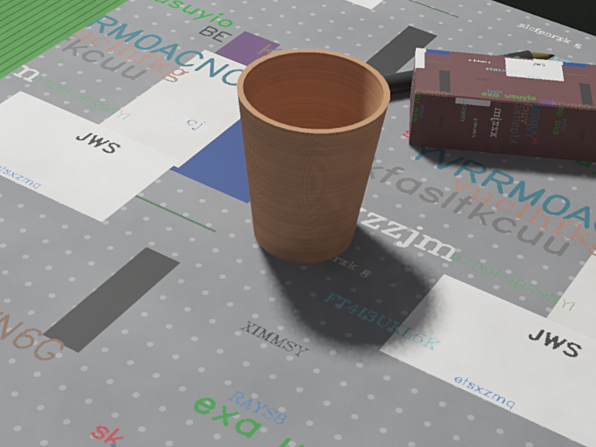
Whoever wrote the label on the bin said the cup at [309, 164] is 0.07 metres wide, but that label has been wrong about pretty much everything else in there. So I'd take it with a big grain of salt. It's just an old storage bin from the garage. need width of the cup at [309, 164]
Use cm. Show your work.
Depth ≈ 66.4 cm
Edges: (245, 162), (376, 147)
Apparent size = √((376 − 245)² + (162 − 147)²) = 132 px
Focal length ≈ 1360 px
True size = depth × apparent size / focal length = 66.4 × 132 / 1360 = 6.4 cm
